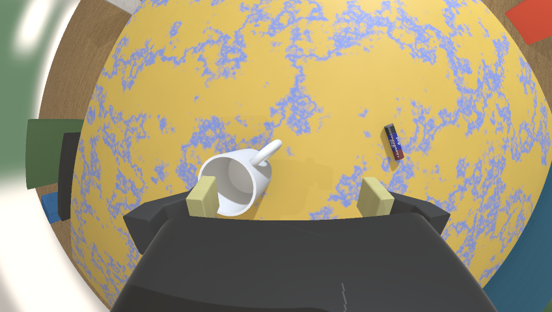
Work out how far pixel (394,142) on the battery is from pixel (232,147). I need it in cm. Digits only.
23
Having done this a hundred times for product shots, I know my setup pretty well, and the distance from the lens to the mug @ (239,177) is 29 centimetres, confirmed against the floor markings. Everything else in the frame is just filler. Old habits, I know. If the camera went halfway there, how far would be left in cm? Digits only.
14.5
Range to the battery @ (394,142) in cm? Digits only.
23.9
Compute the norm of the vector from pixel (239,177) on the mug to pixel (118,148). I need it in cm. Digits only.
29.1
